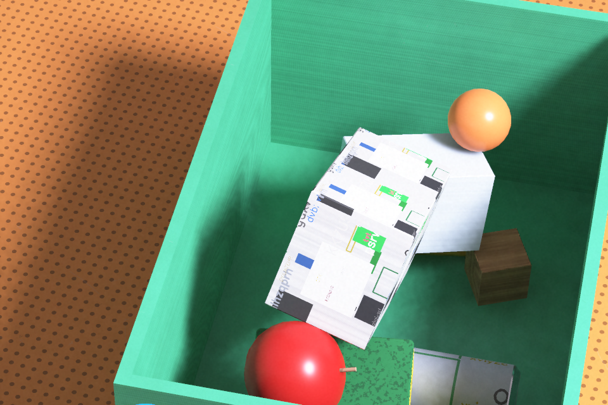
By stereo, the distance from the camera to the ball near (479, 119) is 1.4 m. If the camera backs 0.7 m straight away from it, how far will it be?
Going by the figure you gave, it's 2.1 m.
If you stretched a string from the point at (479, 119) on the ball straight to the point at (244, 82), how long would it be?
0.16 m
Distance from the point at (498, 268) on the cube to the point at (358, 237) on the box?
0.22 m
